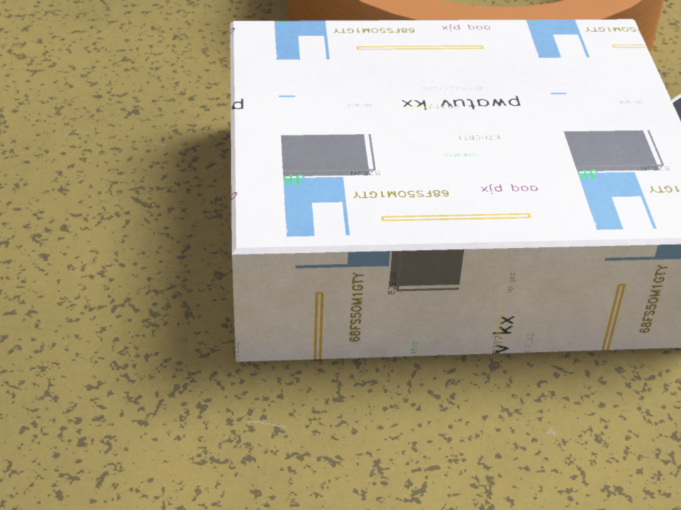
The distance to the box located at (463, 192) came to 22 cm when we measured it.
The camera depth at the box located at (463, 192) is 22 cm.
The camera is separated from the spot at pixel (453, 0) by 32 cm.
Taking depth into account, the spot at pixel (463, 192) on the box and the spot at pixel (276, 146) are 4 cm apart.
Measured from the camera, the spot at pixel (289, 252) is 21 cm away.
